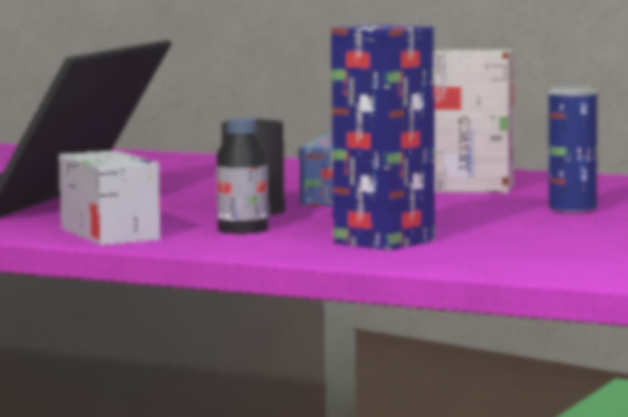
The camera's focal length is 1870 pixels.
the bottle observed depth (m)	1.9
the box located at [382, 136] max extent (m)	0.2
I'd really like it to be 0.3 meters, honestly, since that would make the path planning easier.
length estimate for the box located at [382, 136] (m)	0.2
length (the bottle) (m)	0.1
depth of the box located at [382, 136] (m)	1.8
